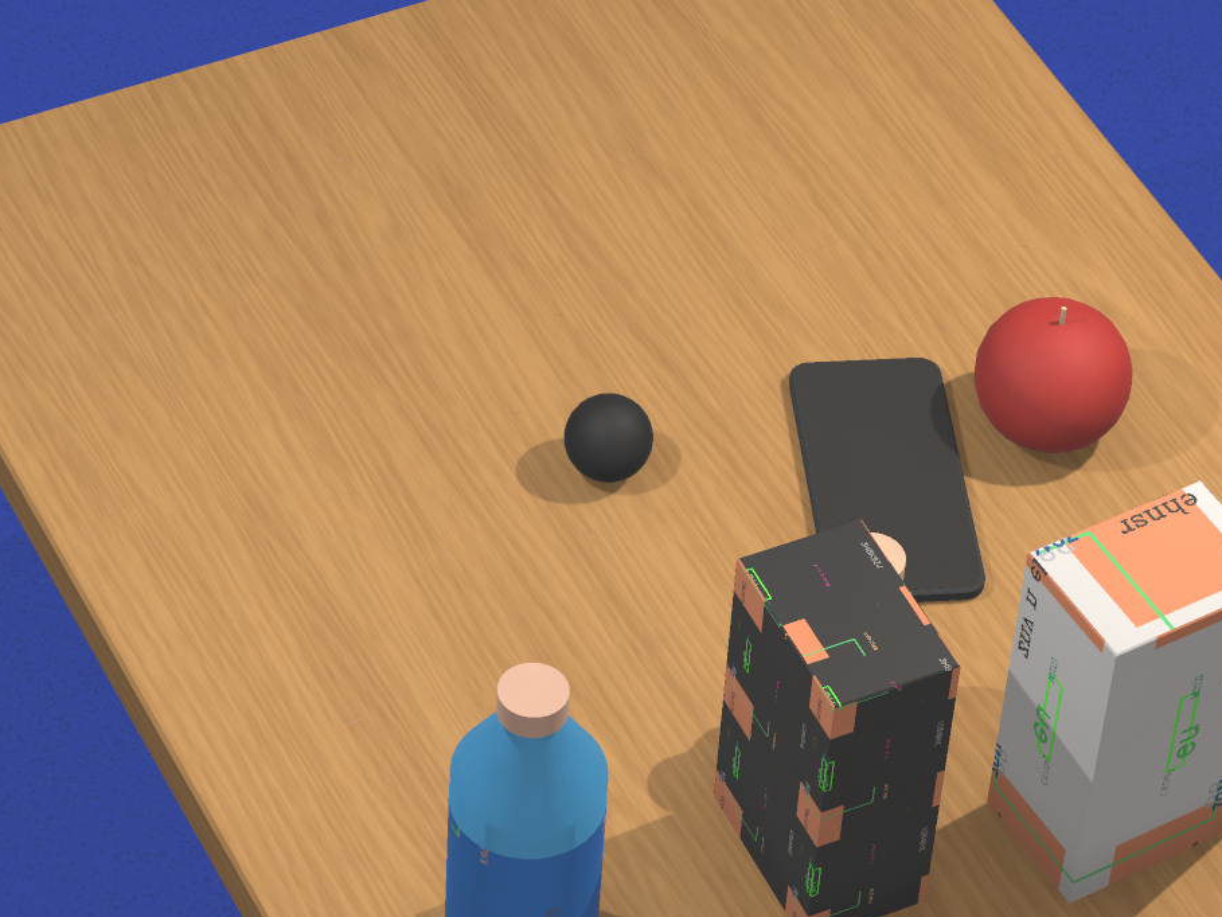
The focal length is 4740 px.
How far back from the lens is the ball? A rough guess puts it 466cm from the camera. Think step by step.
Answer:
True span ≈ 4.2 cm
Endpoints: (568, 418), (647, 457)
Apparent span = √((647 − 568)² + (457 − 418)²) = 88 px
Depth = focal length × true span / apparent span = 4740 × 4.2 / 88 = 226.2 cm
